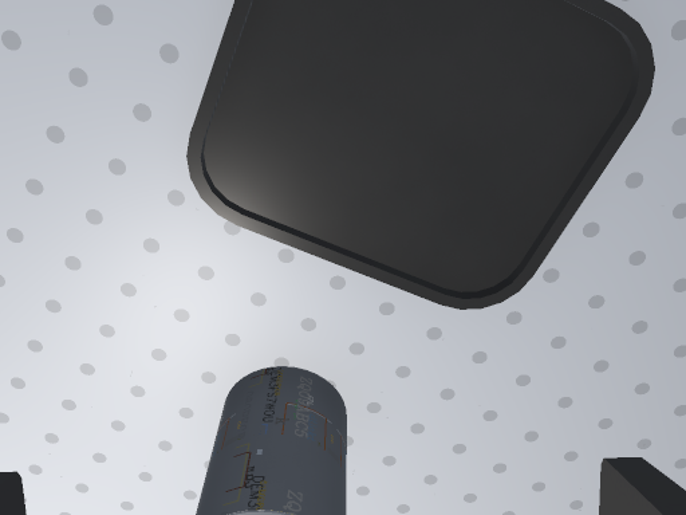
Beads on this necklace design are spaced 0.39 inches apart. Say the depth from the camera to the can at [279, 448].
12 inches
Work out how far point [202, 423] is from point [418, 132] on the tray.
9 inches
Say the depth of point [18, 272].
14 inches
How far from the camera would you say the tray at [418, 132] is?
12 inches
